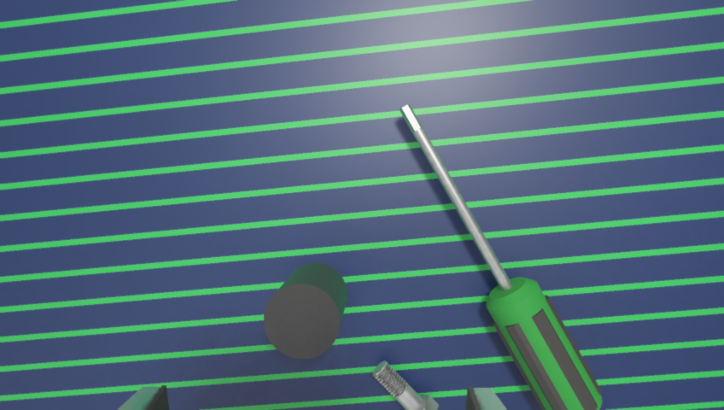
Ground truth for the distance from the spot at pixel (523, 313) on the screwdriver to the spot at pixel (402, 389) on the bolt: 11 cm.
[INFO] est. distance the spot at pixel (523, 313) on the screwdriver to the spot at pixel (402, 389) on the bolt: 11 cm.
